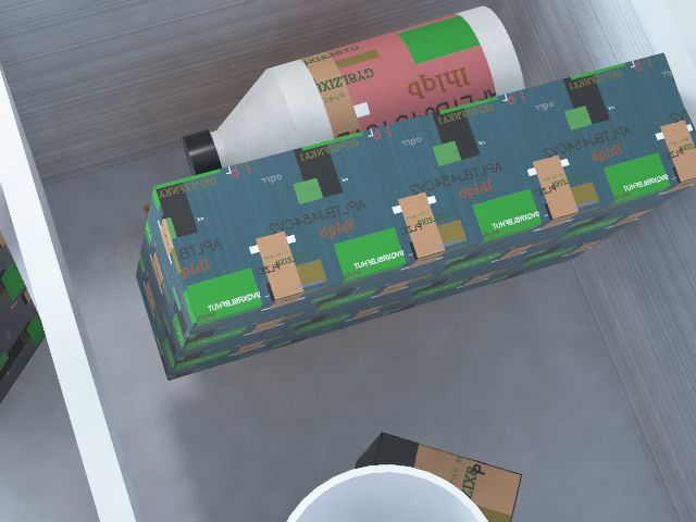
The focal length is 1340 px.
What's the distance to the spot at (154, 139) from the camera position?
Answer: 0.77 meters.
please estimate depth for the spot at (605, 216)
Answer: 0.583 meters.
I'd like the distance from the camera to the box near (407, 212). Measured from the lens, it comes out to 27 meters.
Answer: It looks closer to 0.528 meters, so I'd double-check that 27 meters.
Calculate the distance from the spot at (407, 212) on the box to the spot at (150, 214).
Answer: 0.103 meters.
